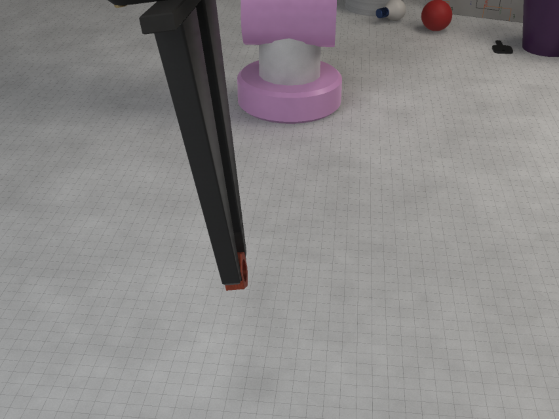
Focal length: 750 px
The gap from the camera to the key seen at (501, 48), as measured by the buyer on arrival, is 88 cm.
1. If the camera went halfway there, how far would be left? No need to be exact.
44 cm
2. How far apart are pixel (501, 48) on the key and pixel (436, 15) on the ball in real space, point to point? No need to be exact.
about 9 cm
